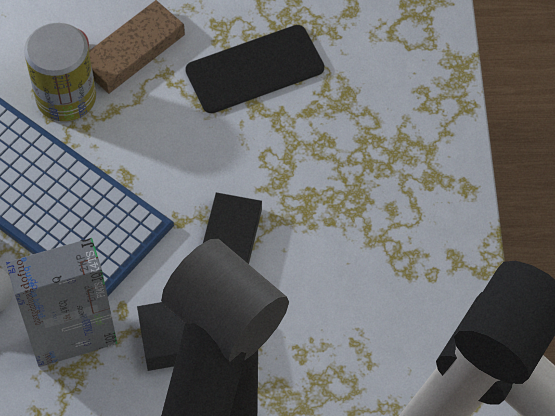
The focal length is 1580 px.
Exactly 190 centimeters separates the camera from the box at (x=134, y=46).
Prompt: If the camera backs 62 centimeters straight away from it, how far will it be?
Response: 252 centimeters

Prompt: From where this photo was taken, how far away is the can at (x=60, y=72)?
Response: 178.4 centimeters

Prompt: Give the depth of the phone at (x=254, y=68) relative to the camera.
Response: 190.4 centimeters

